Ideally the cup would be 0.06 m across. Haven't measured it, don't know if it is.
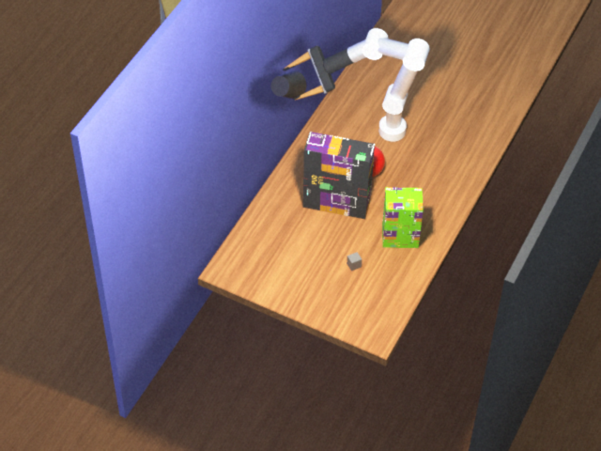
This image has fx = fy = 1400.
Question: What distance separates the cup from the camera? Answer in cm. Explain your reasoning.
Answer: Real size ≈ 6.5 cm
Edges: (283, 74), (294, 96)
Size in the image = sqrt((294 - 283)^2 + (96 - 74)^2) = 25 px
Distance = focal length * real size / size in the image = 1400 * 6.5 / 25 = 364.0 cm
